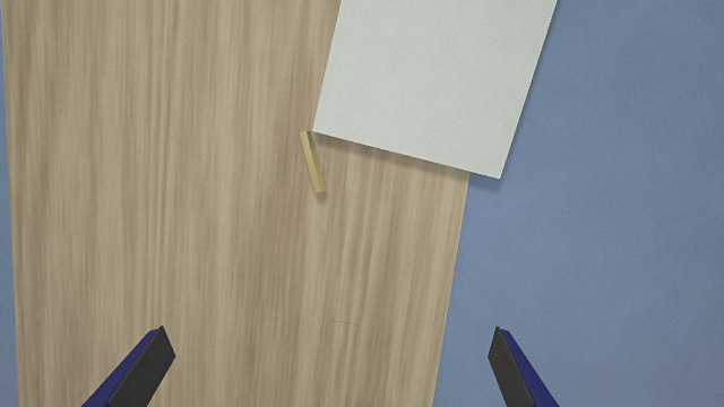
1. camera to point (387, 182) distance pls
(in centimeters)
about 16.7 cm
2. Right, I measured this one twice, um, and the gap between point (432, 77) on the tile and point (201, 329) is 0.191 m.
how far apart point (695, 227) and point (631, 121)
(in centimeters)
about 6.2 cm
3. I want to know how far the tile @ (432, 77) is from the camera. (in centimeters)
about 15.2 cm
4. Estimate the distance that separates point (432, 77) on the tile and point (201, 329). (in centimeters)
19.1 cm
